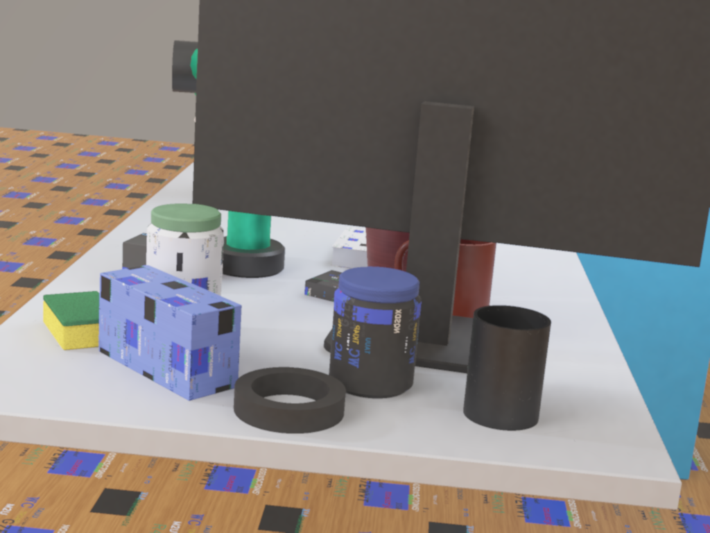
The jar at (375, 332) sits 109.9 cm from the camera.
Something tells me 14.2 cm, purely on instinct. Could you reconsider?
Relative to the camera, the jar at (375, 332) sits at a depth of 109.9 cm.
